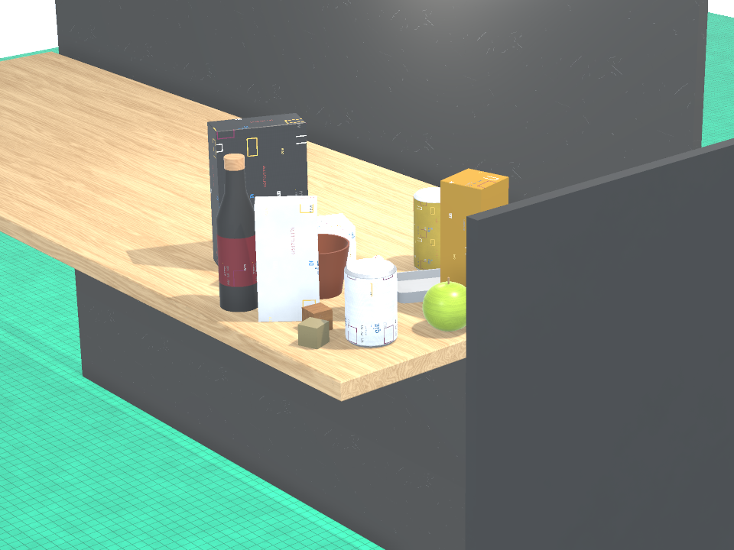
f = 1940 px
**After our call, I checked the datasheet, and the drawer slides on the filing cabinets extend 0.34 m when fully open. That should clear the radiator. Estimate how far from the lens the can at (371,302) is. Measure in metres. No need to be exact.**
2.7 m

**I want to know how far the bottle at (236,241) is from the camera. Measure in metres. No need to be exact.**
2.8 m

